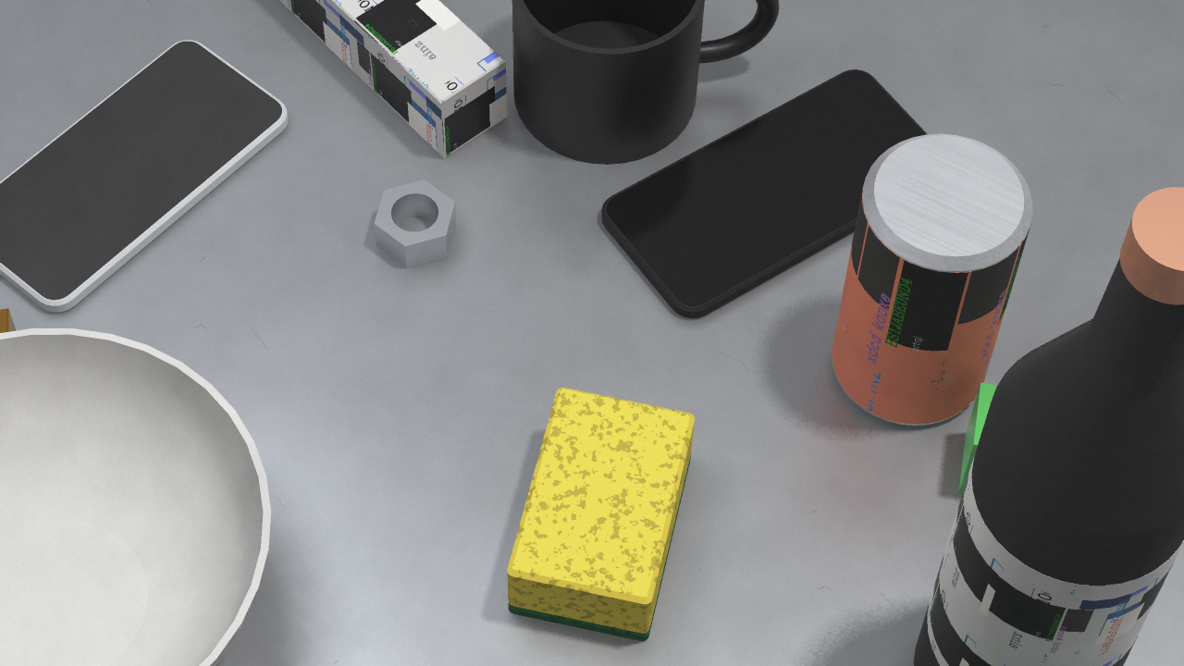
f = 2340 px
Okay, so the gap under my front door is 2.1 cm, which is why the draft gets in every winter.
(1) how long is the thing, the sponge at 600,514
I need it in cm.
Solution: About 9.4 cm.
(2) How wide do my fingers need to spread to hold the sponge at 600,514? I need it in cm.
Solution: About 6 cm.
